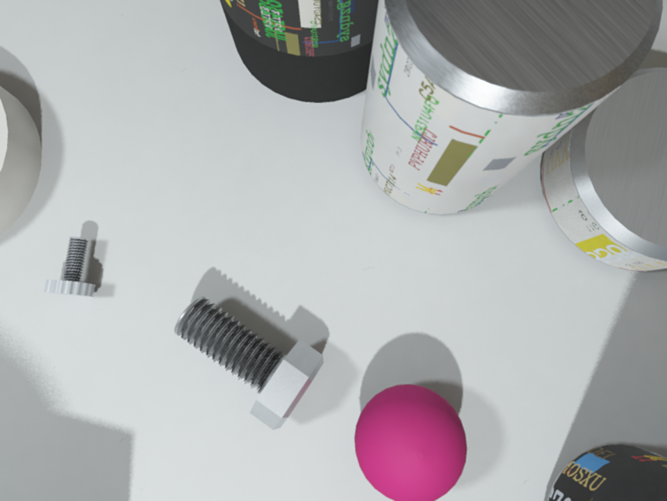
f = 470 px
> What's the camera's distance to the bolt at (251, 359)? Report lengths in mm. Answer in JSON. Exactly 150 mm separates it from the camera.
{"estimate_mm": 150}
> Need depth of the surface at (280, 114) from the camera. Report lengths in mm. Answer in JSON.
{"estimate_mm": 183}
